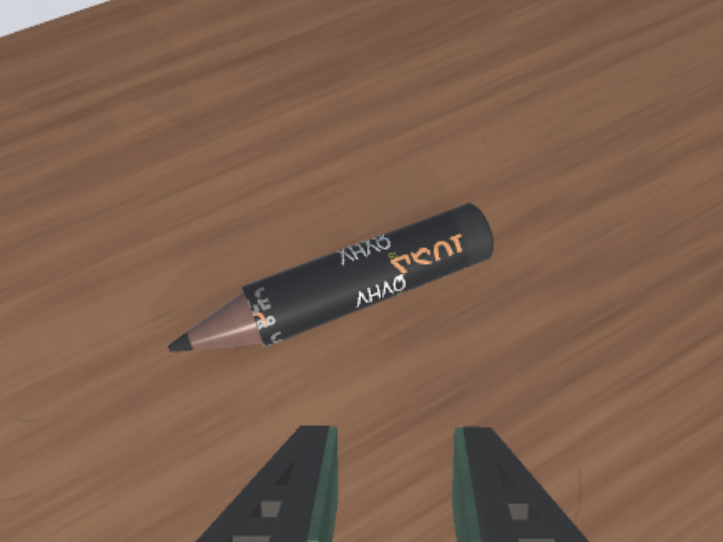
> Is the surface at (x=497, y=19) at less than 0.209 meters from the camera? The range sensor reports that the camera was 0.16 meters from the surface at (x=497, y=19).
yes
